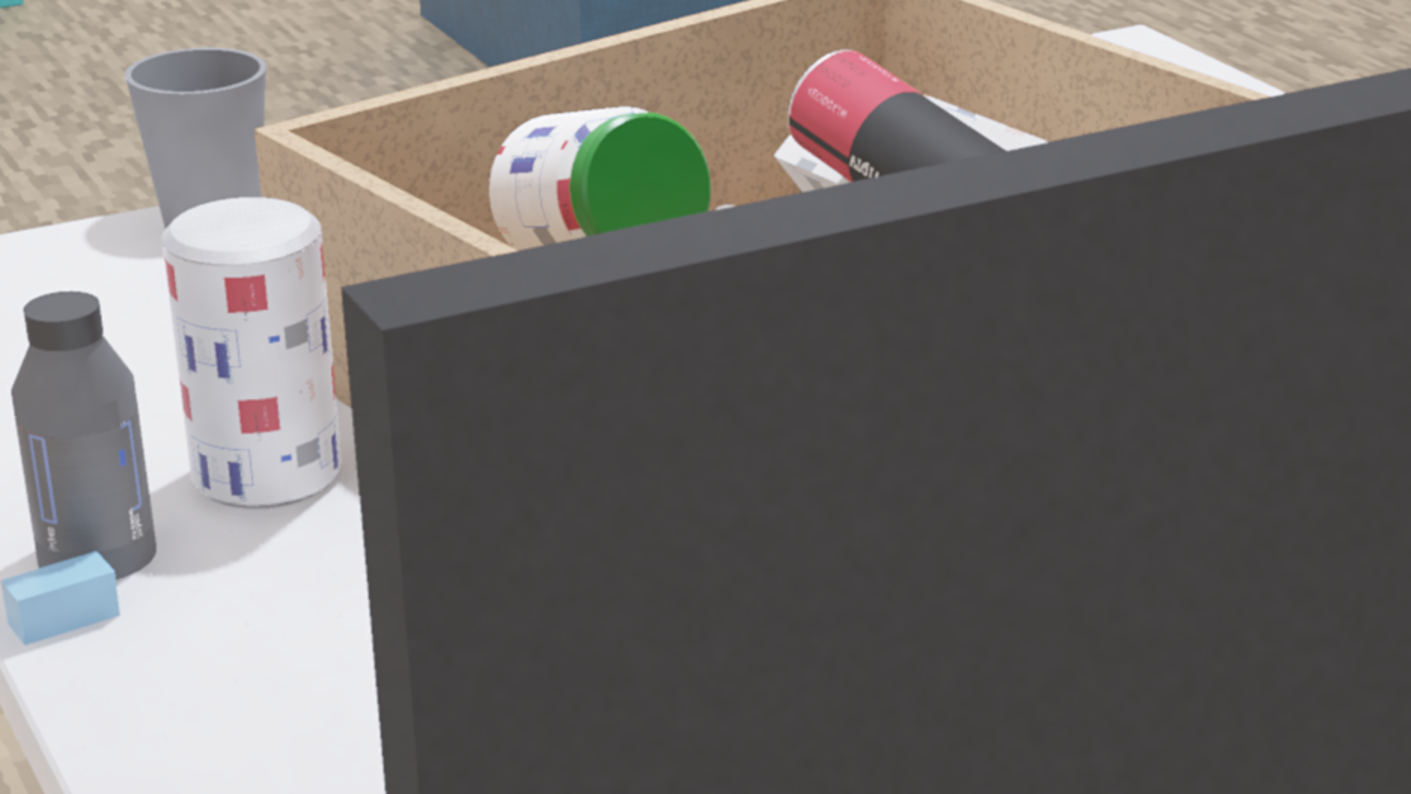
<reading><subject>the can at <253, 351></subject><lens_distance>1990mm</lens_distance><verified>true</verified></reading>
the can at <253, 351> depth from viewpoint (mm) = 1990
